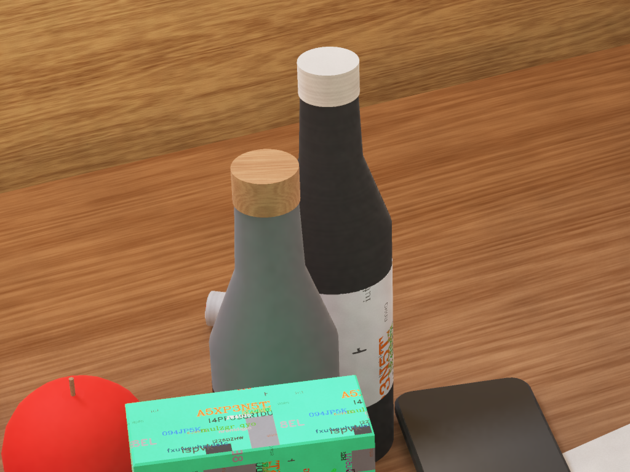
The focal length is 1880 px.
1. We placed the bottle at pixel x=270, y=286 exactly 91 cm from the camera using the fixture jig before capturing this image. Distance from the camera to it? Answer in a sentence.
It's 91 cm away.
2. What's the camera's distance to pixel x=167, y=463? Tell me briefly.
78 cm from the camera.
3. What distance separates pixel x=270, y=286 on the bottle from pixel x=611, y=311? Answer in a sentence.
It comes to 38 cm.
